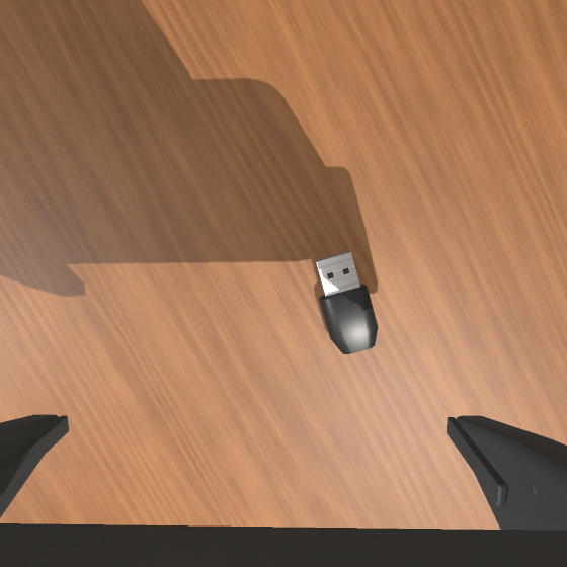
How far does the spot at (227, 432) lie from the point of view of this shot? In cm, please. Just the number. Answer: 15
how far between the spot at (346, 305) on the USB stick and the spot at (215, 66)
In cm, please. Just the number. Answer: 8.9
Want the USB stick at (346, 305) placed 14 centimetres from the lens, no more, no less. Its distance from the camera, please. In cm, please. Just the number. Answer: 13.3
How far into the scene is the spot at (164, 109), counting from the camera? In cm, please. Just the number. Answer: 13.6
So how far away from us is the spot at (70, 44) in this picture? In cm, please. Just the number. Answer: 13.4
